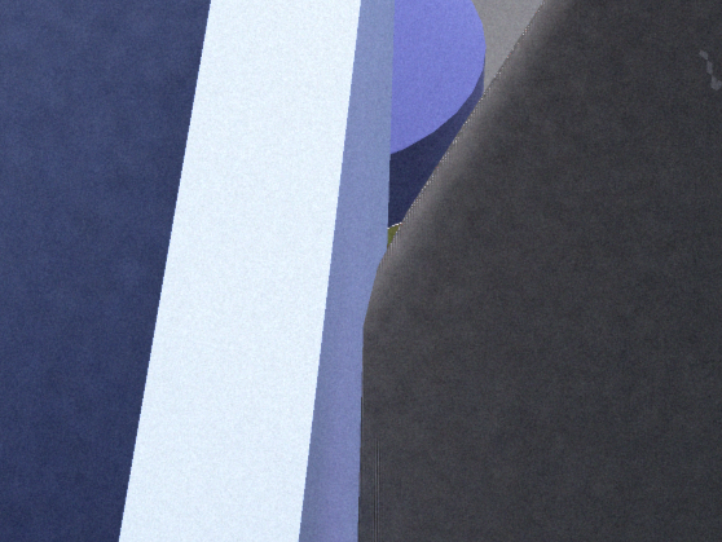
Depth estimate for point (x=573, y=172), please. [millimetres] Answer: The range from the camera to point (x=573, y=172) is 226 millimeters.
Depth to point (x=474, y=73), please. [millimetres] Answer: Relative to the camera, point (x=474, y=73) sits at a depth of 447 millimeters.
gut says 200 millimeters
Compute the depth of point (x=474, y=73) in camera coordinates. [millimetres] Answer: The camera is separated from point (x=474, y=73) by 447 millimeters.
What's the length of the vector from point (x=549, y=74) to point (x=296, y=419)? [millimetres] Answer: The 3D distance between point (x=549, y=74) and point (x=296, y=419) comes to 47 millimeters.
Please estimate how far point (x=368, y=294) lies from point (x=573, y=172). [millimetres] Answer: Between point (x=368, y=294) and point (x=573, y=172), the distance is 142 millimeters.
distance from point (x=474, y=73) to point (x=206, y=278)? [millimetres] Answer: The 3D distance between point (x=474, y=73) and point (x=206, y=278) comes to 171 millimeters.
